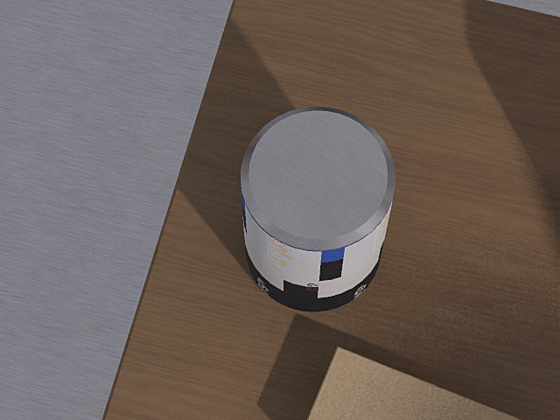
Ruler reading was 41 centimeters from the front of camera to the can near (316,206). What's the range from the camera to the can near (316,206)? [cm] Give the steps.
Depth = 41.0 cm (from the question)
There's nothing to calculate: the depth is 41.0 cm.
